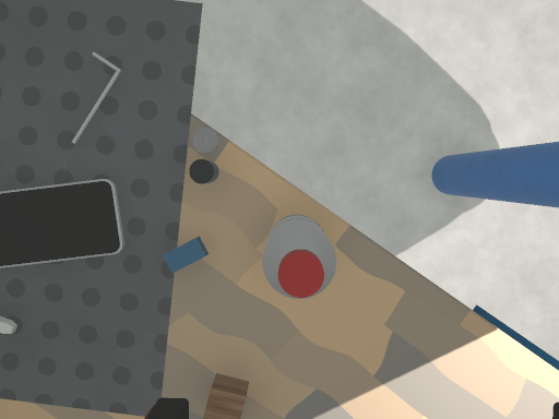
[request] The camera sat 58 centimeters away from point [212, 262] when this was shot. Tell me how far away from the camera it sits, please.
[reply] 58 centimeters
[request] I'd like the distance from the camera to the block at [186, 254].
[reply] 56.2 centimeters
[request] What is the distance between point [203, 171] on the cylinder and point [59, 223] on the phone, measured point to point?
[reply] 19 centimeters
